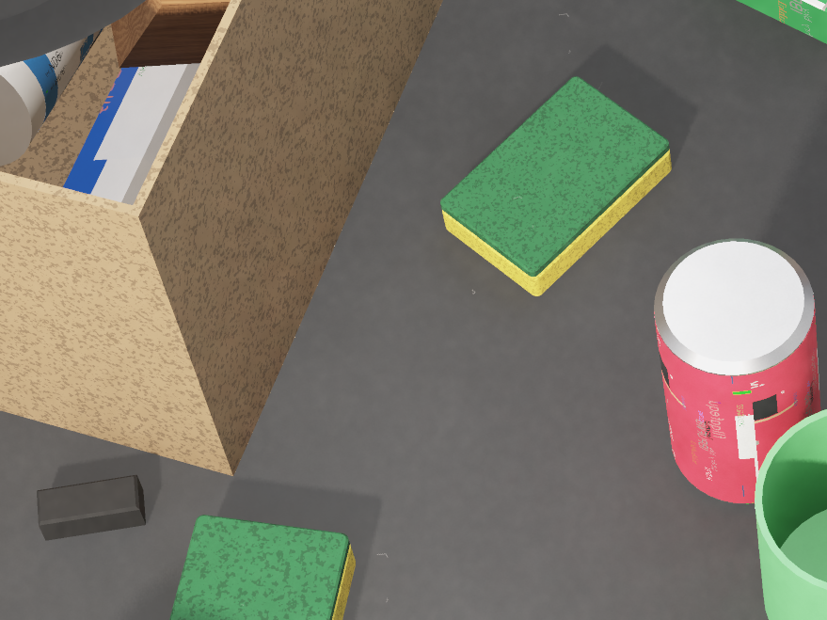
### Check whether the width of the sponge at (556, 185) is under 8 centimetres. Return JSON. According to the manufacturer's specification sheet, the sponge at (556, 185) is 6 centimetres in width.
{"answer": true}

